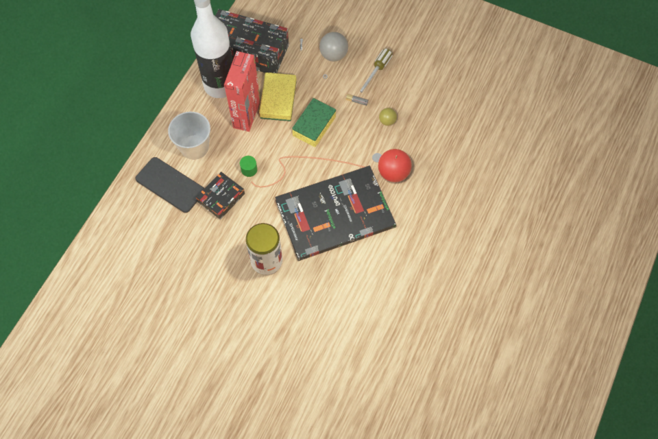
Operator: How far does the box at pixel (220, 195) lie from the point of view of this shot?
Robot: 1.63 metres
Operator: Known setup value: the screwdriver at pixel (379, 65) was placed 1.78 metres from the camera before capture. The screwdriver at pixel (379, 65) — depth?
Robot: 1.78 metres
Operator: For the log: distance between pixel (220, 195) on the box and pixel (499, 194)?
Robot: 0.6 metres
